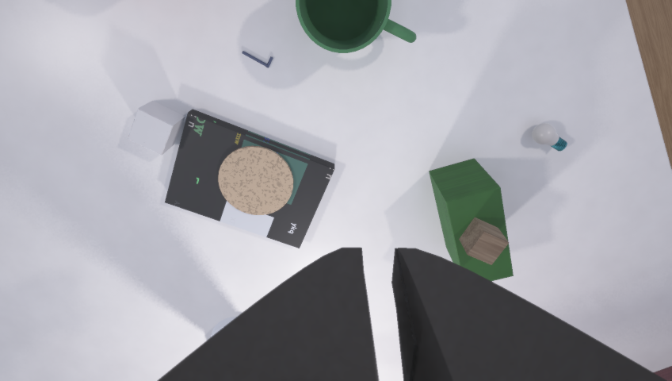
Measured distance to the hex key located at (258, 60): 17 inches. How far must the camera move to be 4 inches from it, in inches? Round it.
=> 13 inches
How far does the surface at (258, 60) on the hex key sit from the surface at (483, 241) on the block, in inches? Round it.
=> 12 inches
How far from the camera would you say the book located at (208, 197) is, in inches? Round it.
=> 19 inches
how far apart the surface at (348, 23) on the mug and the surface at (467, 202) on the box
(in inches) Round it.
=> 9 inches
